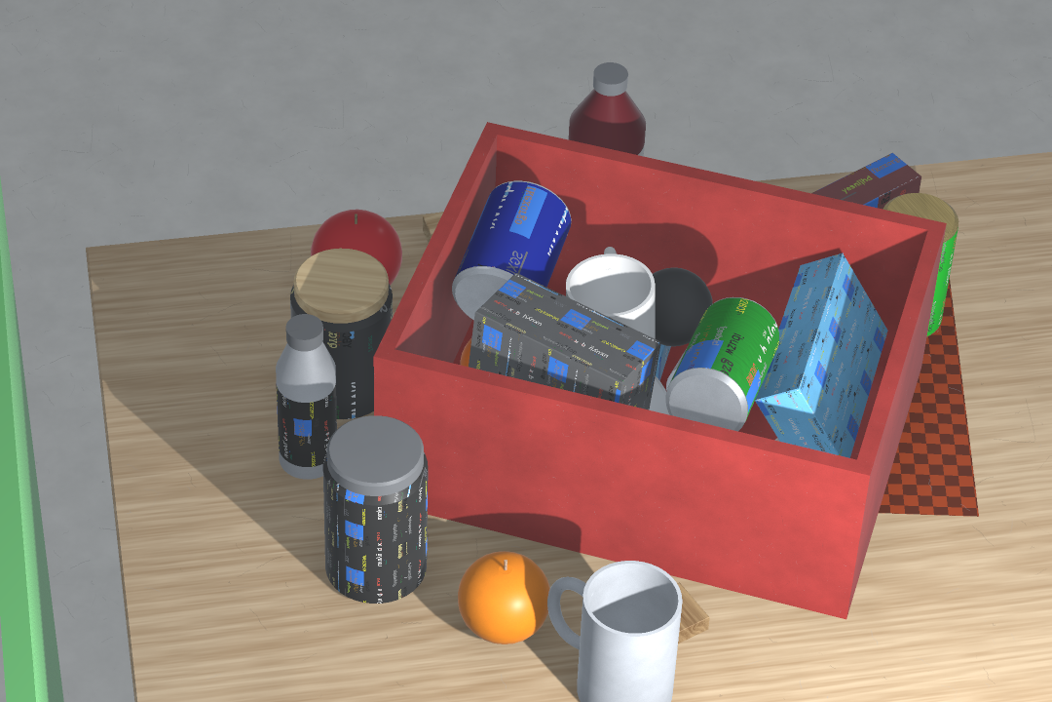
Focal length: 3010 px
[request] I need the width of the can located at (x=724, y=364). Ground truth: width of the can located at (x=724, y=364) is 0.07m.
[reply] 0.07m
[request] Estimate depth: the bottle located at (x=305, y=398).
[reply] 2.63m
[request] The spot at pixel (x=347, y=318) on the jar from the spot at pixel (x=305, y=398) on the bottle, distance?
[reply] 0.09m
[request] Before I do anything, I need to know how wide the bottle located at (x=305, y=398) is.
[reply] 0.05m
